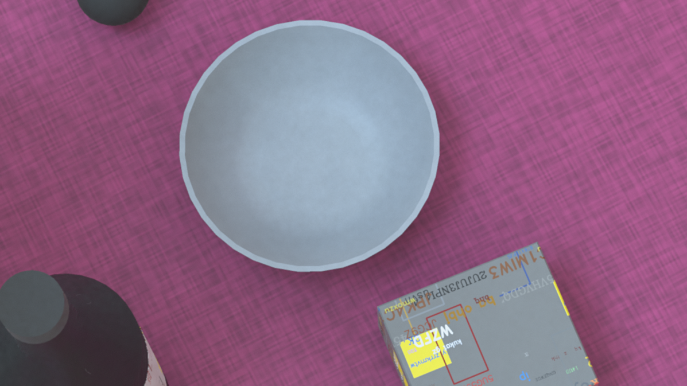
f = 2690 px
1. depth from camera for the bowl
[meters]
1.51
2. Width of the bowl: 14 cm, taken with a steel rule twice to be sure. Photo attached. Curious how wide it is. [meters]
0.14
